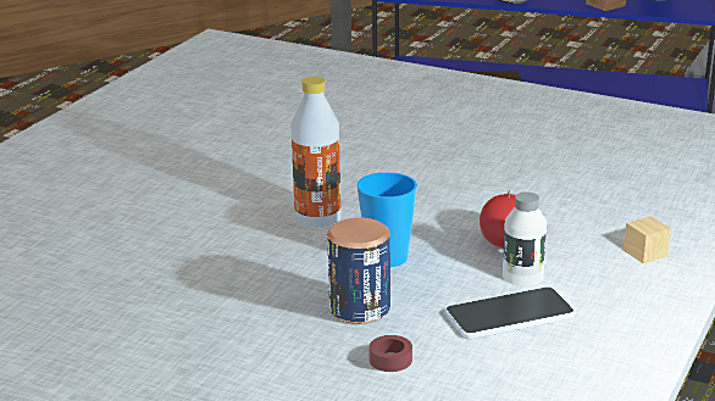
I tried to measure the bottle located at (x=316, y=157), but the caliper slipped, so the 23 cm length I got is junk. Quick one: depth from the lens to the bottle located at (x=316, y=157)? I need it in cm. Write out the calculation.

True size ≈ 20.5 cm
Edges: (313, 77), (318, 225)
Apparent size = √((318 - 313)² + (225 - 77)²) = 148 px
Focal length ≈ 1340 px
Distance from the camera = focal length · true size / apparent size = 1340 · 20.5 / 148 = 185.6 cm
